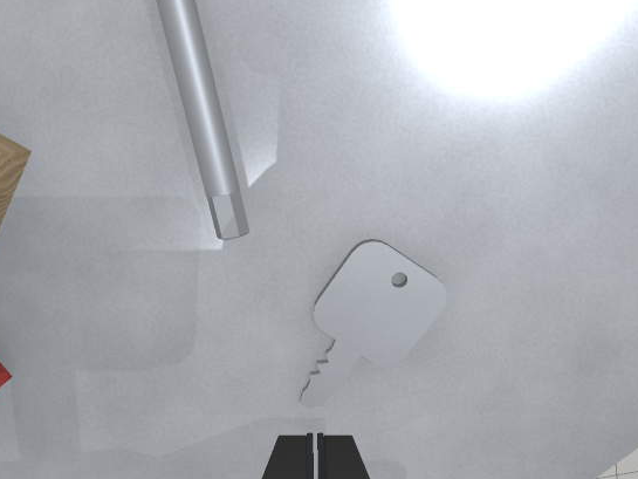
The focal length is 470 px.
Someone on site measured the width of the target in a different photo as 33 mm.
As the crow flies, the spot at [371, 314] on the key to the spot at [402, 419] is 34 mm.
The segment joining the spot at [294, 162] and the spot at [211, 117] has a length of 23 mm.
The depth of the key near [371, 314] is 119 mm.
